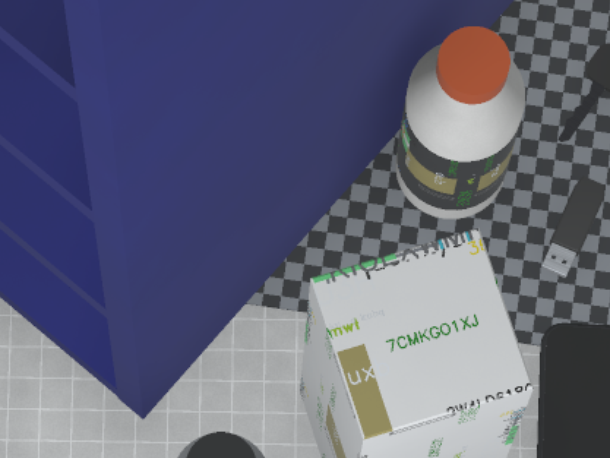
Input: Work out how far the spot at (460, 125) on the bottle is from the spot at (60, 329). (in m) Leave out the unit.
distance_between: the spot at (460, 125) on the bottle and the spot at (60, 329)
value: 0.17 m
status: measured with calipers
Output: 0.17
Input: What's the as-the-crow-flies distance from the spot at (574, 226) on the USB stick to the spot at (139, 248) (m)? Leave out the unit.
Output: 0.27
